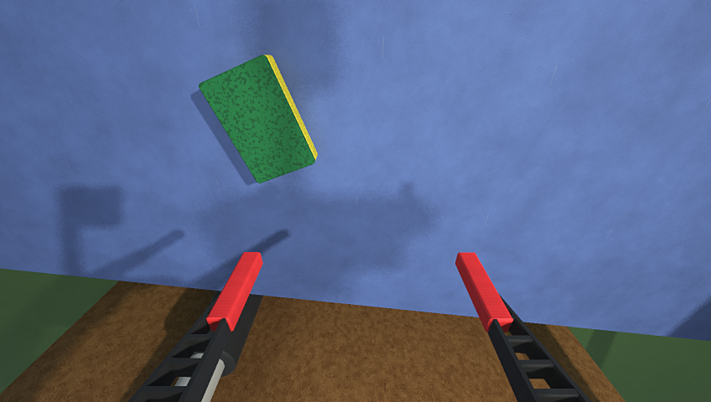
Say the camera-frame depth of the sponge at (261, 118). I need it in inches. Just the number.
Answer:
9.2
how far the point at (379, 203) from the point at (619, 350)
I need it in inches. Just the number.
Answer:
84.4
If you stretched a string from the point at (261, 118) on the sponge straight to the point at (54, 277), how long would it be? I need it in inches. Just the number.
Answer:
70.1
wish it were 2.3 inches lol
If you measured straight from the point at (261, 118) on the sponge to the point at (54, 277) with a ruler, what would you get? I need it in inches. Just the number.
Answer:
70.1
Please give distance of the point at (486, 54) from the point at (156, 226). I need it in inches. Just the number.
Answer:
15.7
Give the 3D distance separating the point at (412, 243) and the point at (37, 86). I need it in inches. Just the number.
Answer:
16.1
